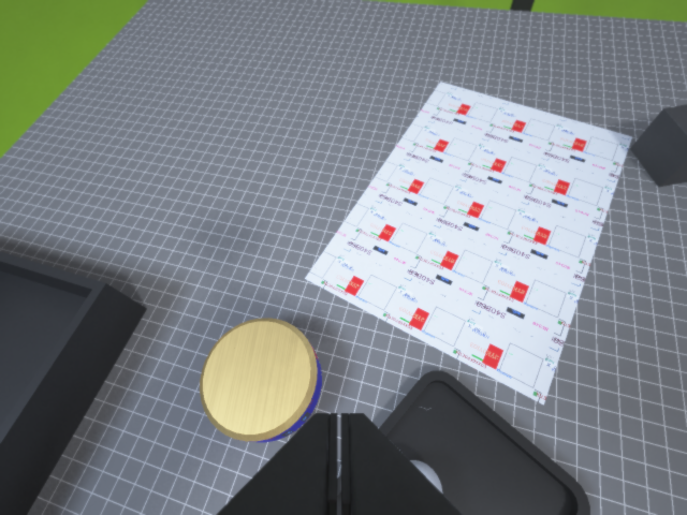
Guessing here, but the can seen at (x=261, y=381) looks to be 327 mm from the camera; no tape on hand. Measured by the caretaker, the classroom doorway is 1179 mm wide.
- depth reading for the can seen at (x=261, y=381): 252 mm.
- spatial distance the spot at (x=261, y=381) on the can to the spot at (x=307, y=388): 33 mm.
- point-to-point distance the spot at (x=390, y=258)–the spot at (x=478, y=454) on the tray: 165 mm.
